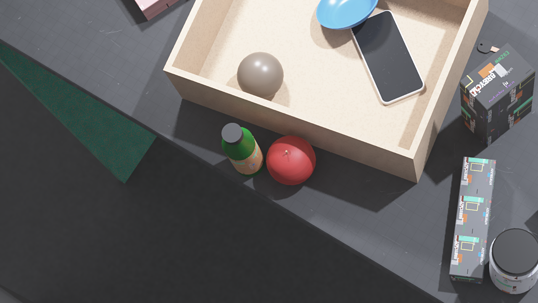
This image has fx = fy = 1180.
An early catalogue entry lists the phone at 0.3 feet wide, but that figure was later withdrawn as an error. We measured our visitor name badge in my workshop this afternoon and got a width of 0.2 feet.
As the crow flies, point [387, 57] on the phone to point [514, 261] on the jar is 1.3 feet.
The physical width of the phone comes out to 0.2 feet.
